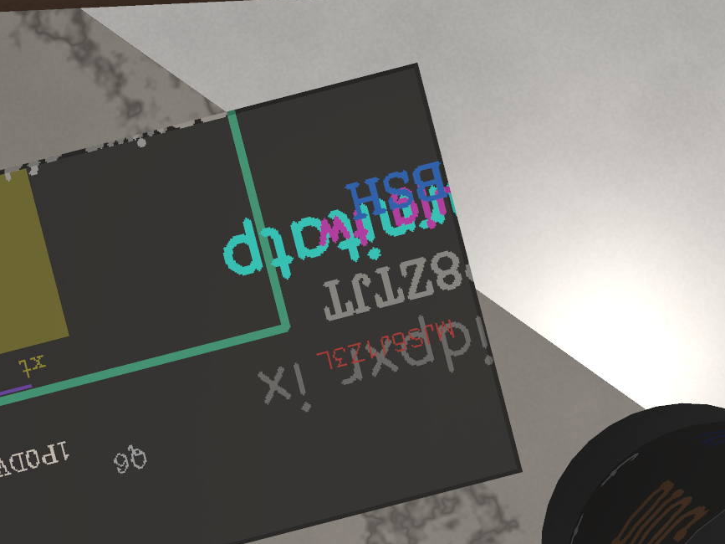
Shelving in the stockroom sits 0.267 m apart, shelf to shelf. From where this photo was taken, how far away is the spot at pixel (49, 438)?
about 0.272 m
